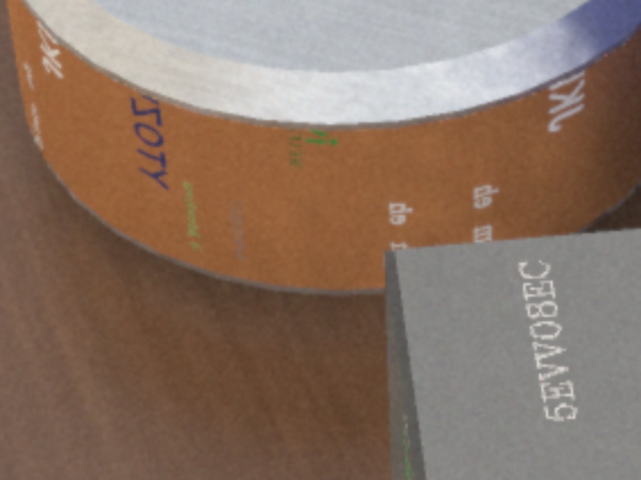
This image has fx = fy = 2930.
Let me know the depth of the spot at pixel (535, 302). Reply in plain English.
The z-distance from the camera to the spot at pixel (535, 302) is 22.6 cm.
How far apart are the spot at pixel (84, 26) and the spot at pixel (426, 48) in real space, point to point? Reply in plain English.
The segment joining the spot at pixel (84, 26) and the spot at pixel (426, 48) has a length of 4 cm.
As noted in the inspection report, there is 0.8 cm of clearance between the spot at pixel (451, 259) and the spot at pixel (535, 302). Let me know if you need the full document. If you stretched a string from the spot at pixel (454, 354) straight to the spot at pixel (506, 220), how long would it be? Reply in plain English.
The direct distance between the spot at pixel (454, 354) and the spot at pixel (506, 220) works out to 11.7 cm.
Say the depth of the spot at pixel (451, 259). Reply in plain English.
In camera coordinates, the spot at pixel (451, 259) has a depth of 23 cm.
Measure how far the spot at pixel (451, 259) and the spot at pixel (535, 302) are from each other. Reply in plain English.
The Euclidean distance from the spot at pixel (451, 259) to the spot at pixel (535, 302) measures 0.8 cm.
